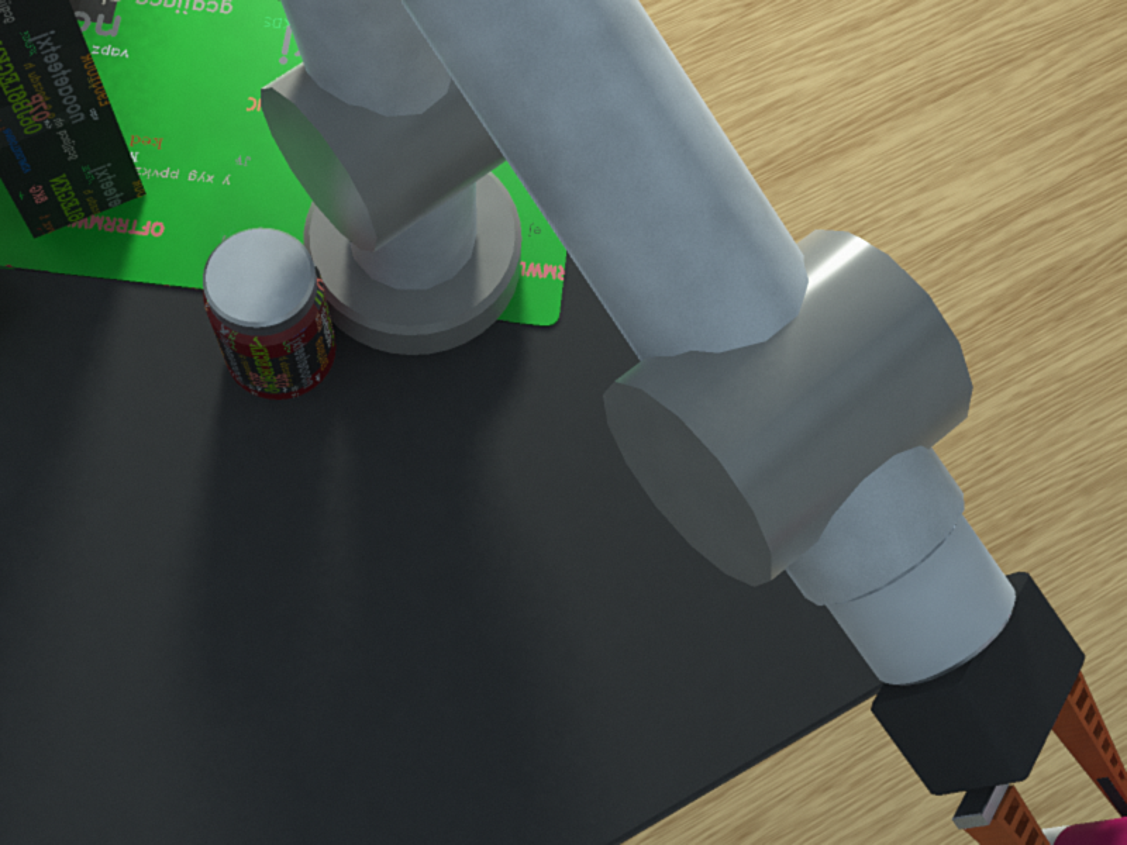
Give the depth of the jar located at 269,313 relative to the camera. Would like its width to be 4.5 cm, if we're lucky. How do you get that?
Real size ≈ 6.1 cm
Edge pixels: (214, 331), (324, 295)
Size in pixels = √((324 - 214)² + (331 - 295)²) = 116 px
Focal length ≈ 1580 px
Distance = focal length × real size / size in pixels = 1580 × 6.1 / 116 = 83.1 cm
